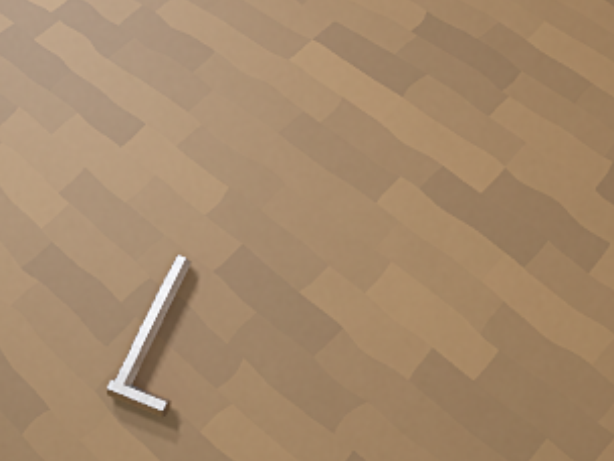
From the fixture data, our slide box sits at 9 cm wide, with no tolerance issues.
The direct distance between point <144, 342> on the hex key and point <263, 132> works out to 7 cm.
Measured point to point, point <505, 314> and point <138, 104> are 12 cm apart.
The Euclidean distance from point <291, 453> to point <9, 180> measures 12 cm.
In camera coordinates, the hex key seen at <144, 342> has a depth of 20 cm.
